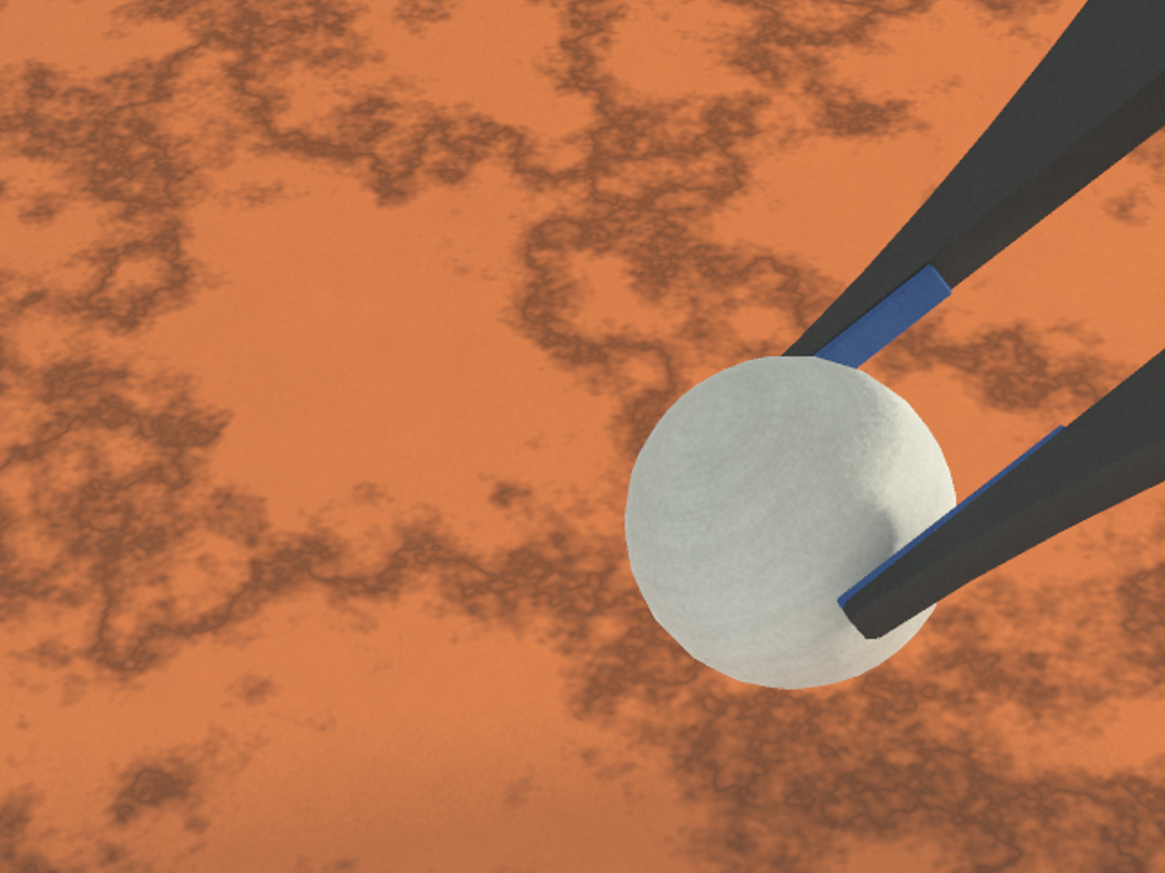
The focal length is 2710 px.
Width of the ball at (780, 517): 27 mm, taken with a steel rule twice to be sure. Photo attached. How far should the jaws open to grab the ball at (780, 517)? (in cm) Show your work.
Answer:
Real span = 2.7 cm, as given
So the width is 2.7 cm.
